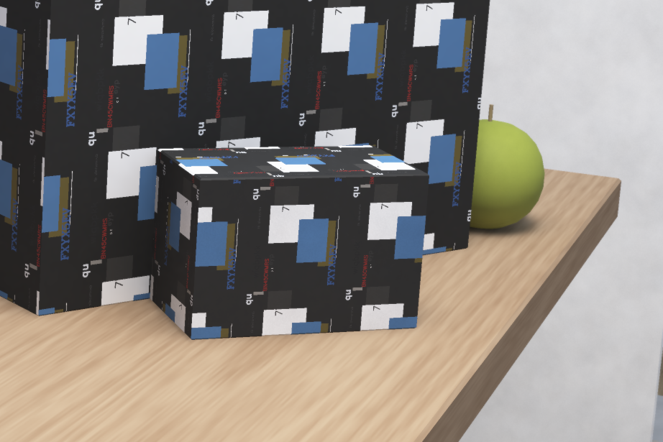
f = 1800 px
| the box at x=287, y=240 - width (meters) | 0.134 |
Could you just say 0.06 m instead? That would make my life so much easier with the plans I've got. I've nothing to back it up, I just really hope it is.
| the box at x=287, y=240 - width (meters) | 0.134 |
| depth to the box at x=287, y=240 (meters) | 0.859 |
